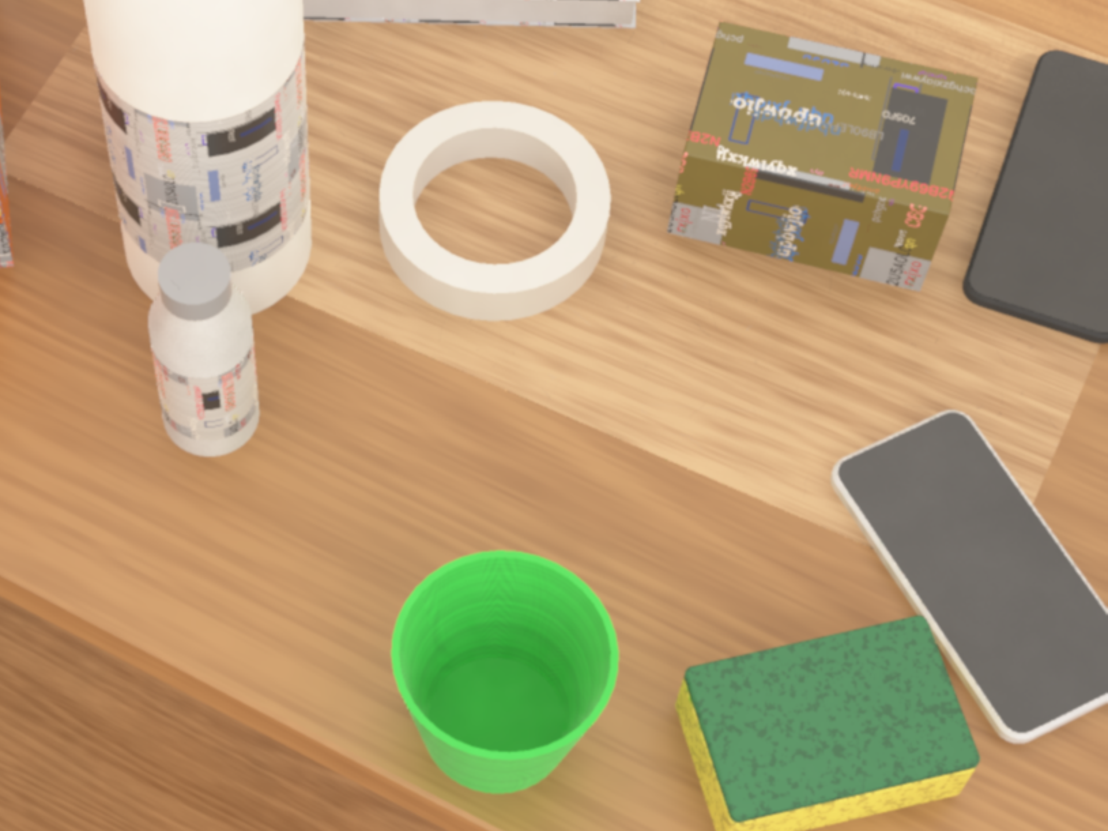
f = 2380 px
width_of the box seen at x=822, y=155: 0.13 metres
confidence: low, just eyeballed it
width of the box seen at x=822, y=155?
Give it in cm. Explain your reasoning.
Distance ≈ 105.4 cm
Edges: (690, 127), (954, 185)
Apparent size = √((954 - 690)² + (185 - 127)²) = 270 px
Physical size = distance · apparent size / focal length = 105.4 · 270 / 2380 = 12.0 cm
